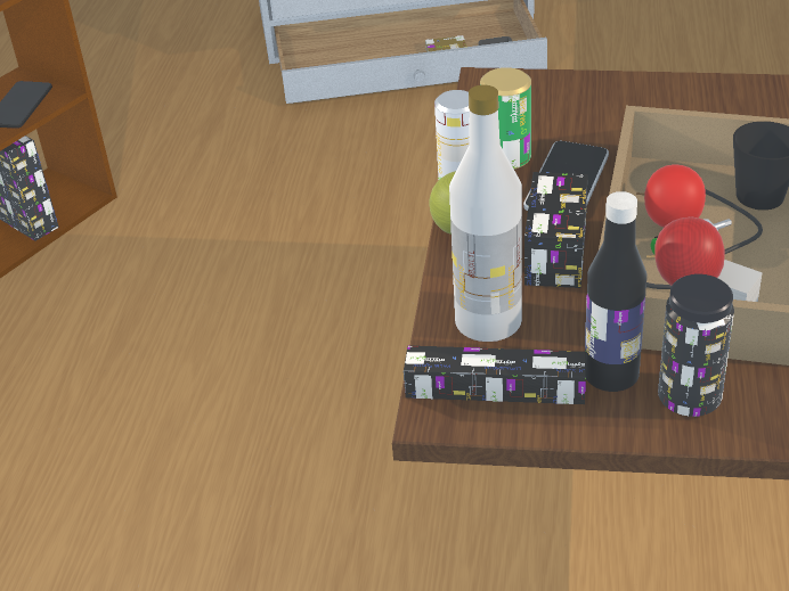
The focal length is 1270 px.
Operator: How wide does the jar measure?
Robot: Probably around 0.06 meters.
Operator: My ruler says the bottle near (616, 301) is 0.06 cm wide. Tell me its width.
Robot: That 0.06 cm doesn't fit this picture. I'd estimate 0.06 meters.
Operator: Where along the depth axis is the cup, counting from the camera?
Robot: Close to 1.55 meters.
